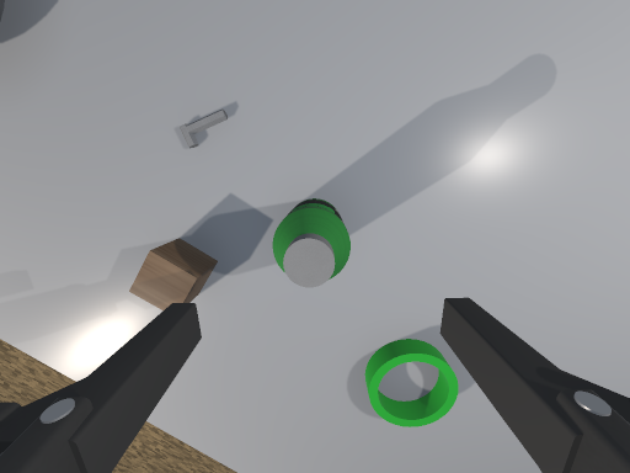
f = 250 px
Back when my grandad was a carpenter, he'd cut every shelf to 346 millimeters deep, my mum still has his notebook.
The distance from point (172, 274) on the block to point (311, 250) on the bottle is 150 millimeters.
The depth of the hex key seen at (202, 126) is 230 millimeters.
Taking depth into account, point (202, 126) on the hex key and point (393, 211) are 198 millimeters apart.
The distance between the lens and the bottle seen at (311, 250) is 143 millimeters.
